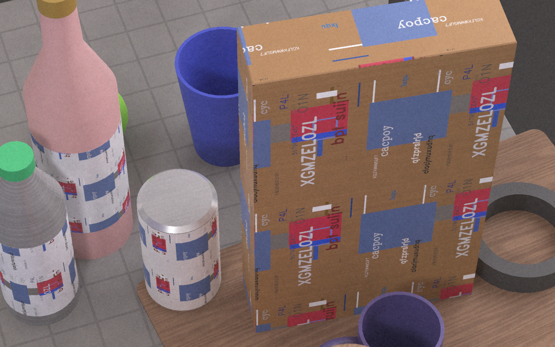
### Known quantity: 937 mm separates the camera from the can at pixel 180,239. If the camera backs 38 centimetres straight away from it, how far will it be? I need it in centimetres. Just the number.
131.7

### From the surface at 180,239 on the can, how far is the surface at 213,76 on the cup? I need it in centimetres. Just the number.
16.9

